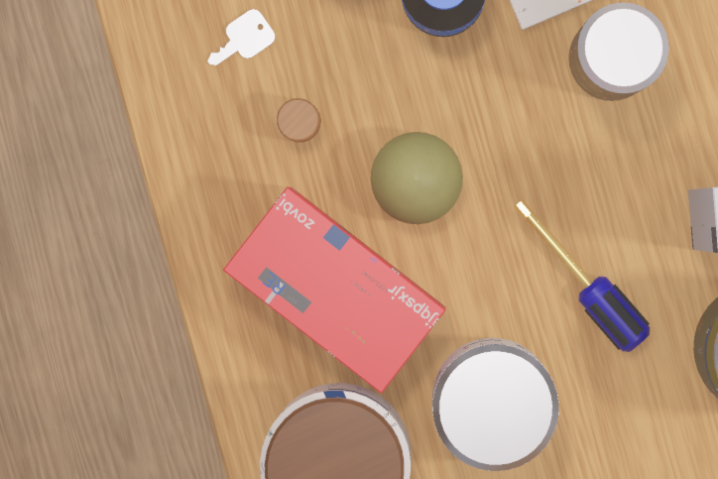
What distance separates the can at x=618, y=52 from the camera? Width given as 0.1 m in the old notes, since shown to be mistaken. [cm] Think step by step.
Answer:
Real span ≈ 5.2 cm
Opposite edges: (587, 21), (650, 84)
Span in the image = sqrt((650 - 587)^2 + (84 - 21)^2) = 89 px
Focal length ≈ 3300 px
Distance from the camera = focal length * real span / span in the image = 3300 * 5.2 / 89 = 192.8 cm
